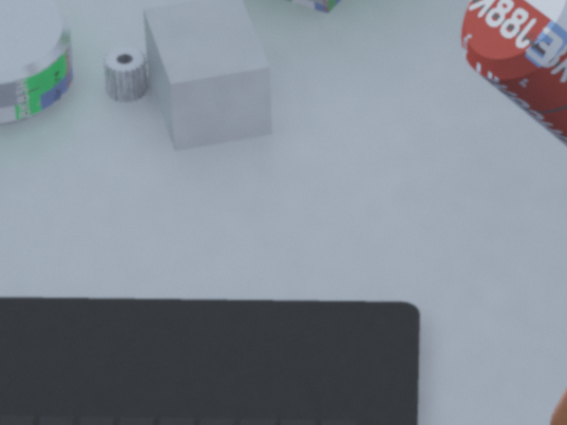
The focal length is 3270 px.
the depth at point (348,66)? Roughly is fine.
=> 6 ft
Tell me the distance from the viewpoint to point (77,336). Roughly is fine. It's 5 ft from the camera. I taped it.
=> 5 ft
